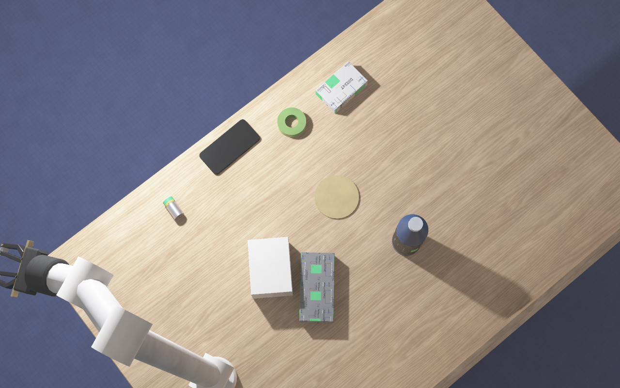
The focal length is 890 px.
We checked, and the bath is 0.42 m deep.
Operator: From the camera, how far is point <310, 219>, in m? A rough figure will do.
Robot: 2.1
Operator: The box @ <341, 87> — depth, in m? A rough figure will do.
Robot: 2.1
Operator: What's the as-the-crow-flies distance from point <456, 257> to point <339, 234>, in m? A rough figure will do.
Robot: 0.3
